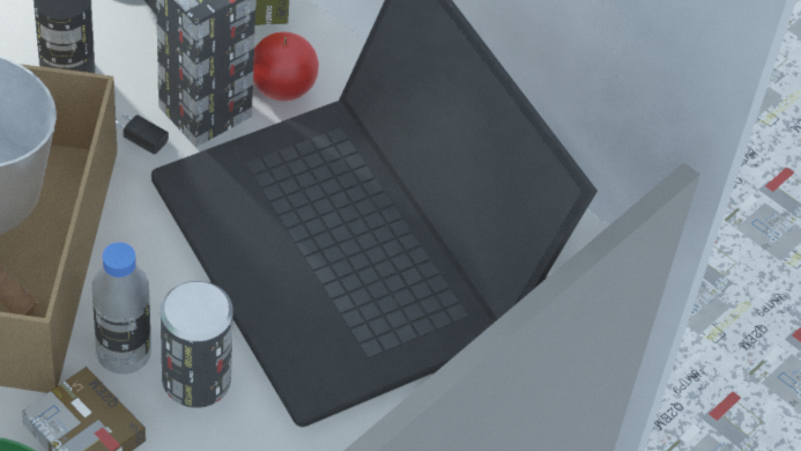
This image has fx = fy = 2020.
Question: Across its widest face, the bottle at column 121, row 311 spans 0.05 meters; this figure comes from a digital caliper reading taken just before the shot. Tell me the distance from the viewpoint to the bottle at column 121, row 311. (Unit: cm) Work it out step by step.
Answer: Actual size = 5.0 cm (given)
Edges: (94, 309), (149, 306)
Apparent size = √((149 - 94)² + (309 - 306)²) = 55 px
Distance from the camera = focal length × actual size / apparent size = 2020 × 5.0 / 55 = 183.6 cm
